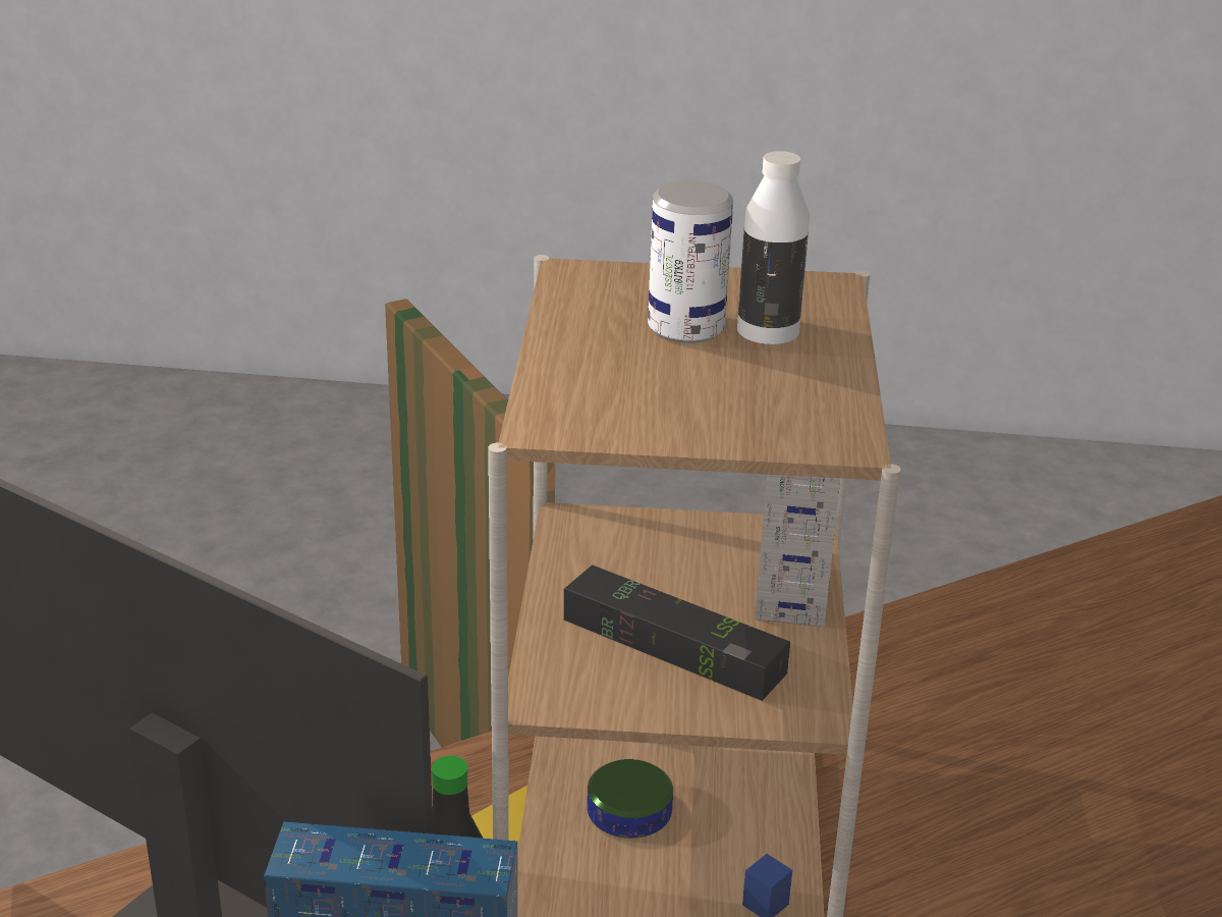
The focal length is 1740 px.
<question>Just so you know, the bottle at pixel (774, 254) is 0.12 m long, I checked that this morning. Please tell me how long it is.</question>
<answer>0.12 m.</answer>
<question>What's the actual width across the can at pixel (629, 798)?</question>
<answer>0.06 m.</answer>
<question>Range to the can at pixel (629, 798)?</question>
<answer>1.27 m.</answer>
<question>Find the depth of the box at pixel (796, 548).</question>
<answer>1.14 m.</answer>
